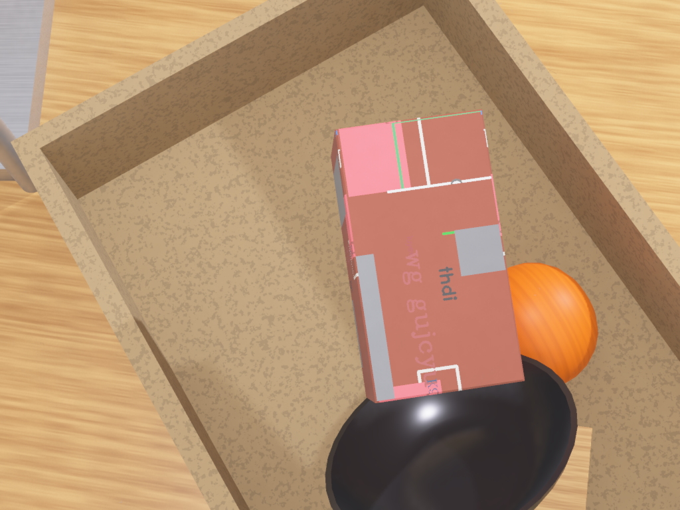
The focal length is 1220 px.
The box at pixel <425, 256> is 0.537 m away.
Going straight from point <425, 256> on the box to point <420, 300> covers 0.019 m.
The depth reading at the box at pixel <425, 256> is 0.537 m.
